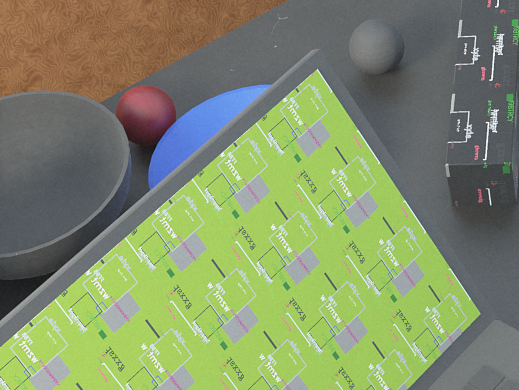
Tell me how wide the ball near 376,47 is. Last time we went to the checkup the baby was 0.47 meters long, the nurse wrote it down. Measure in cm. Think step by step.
Depth ≈ 123.7 cm
Opposite edges: (357, 27), (396, 66)
Apparent span = √((396 − 357)² + (66 − 27)²) = 55 px
Focal length ≈ 1740 px
Real span = depth × apparent span ÷ focal length = 123.7 × 55 ÷ 1740 = 3.9 cm
